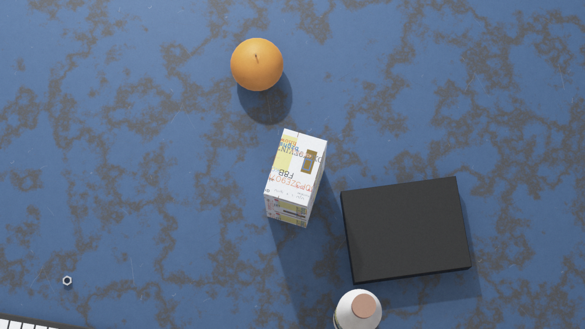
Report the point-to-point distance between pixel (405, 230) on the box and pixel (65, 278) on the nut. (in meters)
0.5 metres
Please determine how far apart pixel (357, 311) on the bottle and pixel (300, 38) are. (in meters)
0.5 metres
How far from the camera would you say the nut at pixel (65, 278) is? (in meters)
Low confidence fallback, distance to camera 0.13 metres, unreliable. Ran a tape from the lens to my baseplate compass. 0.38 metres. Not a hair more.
1.45 metres
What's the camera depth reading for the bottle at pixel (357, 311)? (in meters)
1.22 metres
